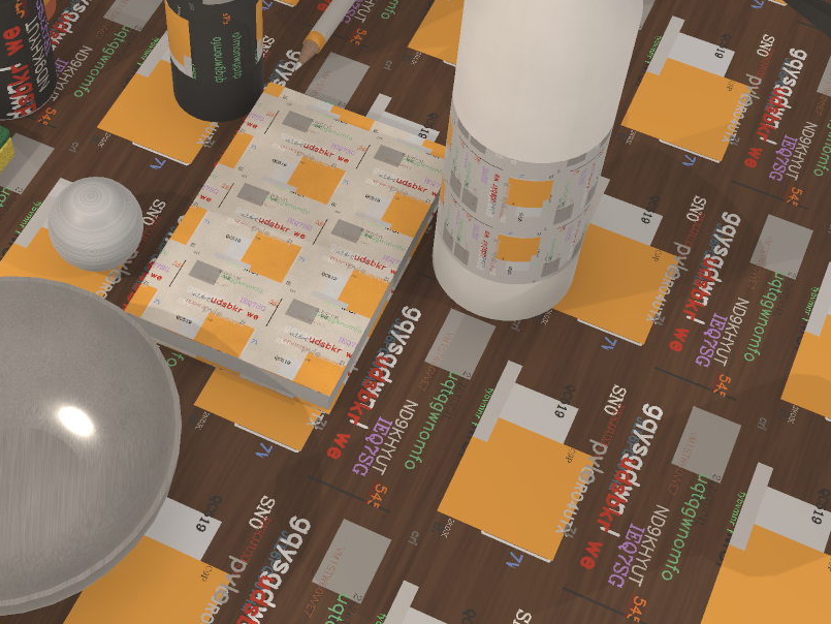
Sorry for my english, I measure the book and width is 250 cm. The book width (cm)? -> About 13.7 cm, going by the photo. Is 250 cm a typo?
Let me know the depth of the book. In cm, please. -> approx. 95.4 cm
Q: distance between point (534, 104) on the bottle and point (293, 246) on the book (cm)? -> approx. 21.9 cm
